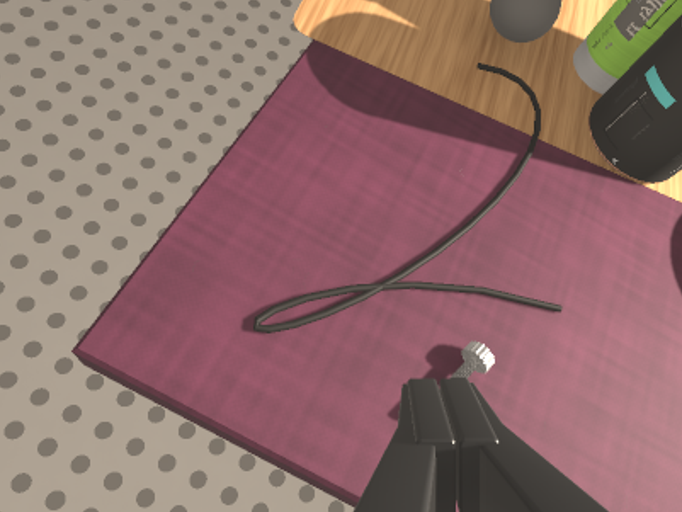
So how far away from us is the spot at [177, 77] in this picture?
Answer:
1.08 m
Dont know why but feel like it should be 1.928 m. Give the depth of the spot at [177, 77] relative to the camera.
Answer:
1.08 m
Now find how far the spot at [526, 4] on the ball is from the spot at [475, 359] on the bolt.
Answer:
0.212 m
